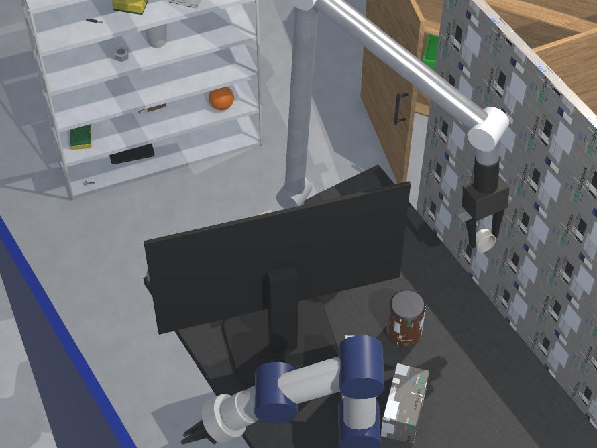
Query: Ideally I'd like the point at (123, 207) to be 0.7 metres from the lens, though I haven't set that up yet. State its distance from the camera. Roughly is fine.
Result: 4.1 metres
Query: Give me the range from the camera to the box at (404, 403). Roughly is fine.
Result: 2.6 metres
